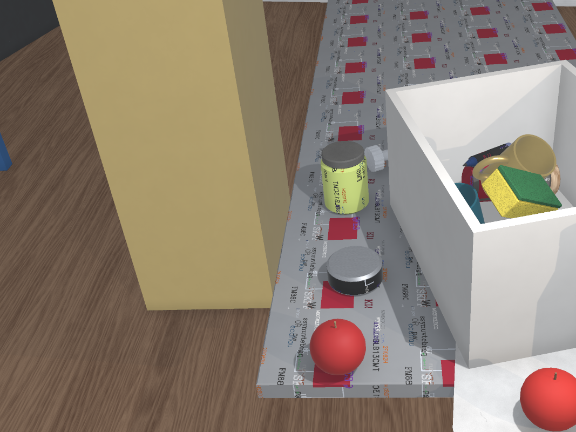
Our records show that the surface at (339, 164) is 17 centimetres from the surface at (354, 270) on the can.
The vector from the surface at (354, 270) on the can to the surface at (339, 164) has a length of 17 centimetres.
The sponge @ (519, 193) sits 71 centimetres from the camera.
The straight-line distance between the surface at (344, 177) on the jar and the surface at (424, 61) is 55 centimetres.
